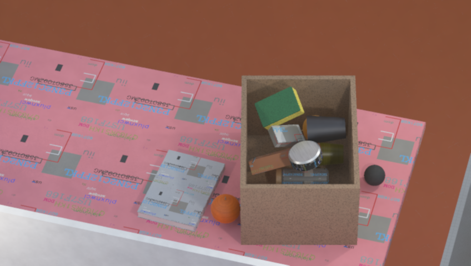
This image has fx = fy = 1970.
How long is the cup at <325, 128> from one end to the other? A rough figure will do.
0.1m

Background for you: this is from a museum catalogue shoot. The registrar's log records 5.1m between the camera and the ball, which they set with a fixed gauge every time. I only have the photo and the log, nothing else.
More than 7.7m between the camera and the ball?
no

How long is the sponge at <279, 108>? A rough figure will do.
0.1m

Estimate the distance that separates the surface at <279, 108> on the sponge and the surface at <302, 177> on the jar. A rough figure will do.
0.2m

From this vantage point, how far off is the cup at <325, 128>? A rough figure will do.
5m

